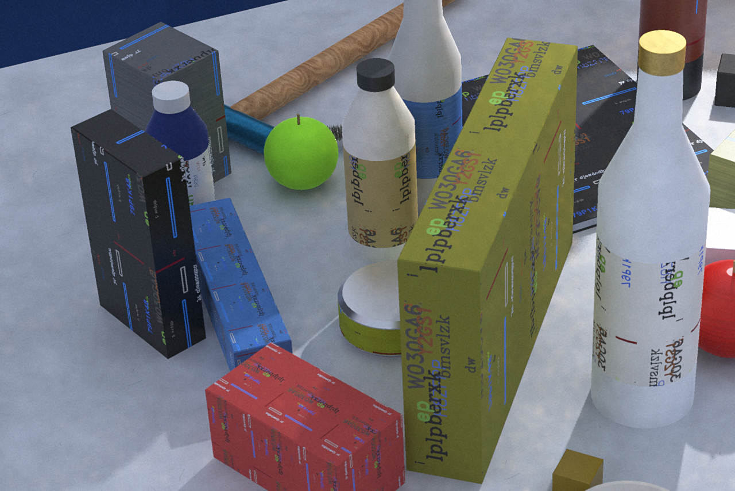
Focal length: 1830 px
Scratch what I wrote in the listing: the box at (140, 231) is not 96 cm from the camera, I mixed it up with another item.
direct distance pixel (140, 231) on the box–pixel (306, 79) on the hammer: 40 cm
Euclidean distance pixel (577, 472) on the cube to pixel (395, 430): 13 cm
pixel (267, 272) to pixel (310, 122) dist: 15 cm
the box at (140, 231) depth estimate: 136 cm
